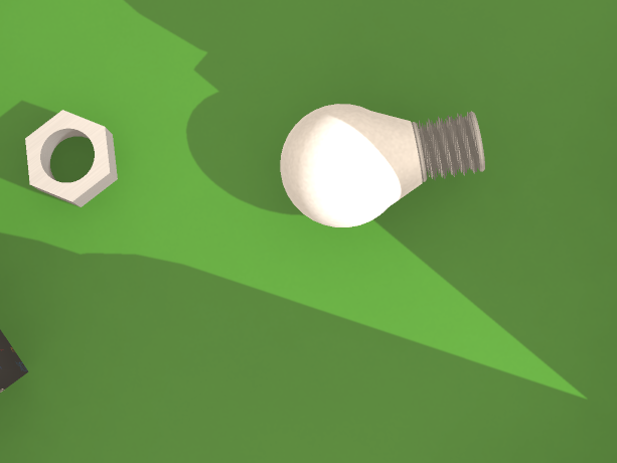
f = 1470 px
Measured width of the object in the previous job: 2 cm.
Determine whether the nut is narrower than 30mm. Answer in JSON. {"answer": true}
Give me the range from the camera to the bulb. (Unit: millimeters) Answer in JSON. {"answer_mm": 268}
